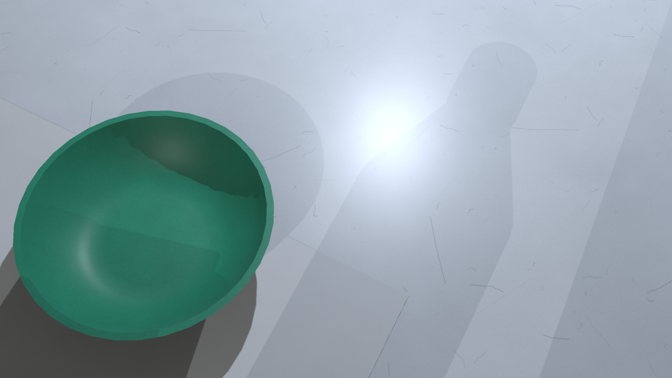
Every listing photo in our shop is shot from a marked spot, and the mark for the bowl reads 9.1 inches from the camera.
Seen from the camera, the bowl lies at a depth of 9.1 inches.
